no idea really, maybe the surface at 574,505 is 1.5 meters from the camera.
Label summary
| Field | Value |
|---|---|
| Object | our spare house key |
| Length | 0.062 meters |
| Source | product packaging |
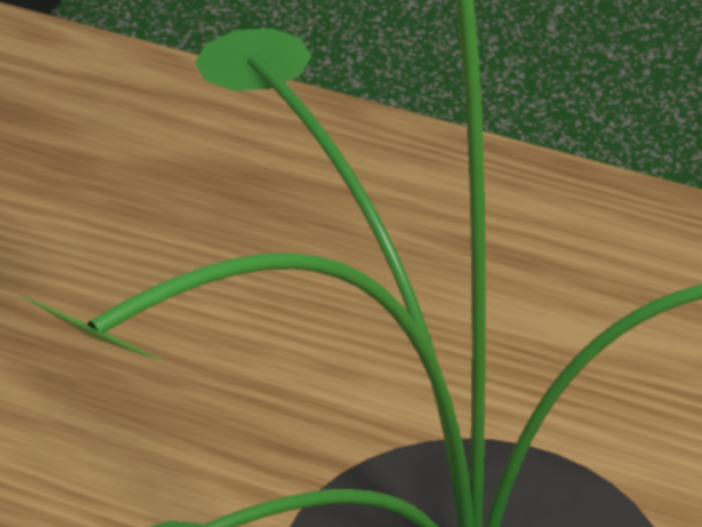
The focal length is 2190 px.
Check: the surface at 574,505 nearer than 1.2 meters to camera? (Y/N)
Y.
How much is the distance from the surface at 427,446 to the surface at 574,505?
~0.053 meters
